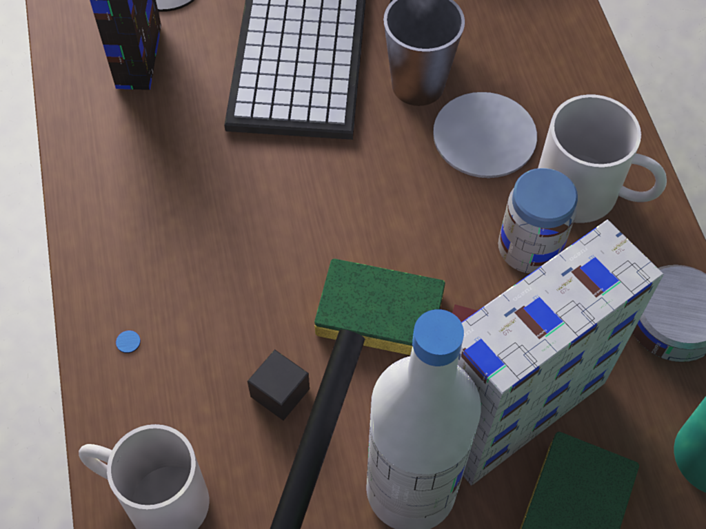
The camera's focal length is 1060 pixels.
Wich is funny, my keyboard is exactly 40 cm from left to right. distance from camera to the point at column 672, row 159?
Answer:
~216.3 cm
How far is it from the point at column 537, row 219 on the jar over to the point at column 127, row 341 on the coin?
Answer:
~38.2 cm
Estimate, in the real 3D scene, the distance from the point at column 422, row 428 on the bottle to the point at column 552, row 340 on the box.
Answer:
~11.7 cm
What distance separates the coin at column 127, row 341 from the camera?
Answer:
~95.7 cm
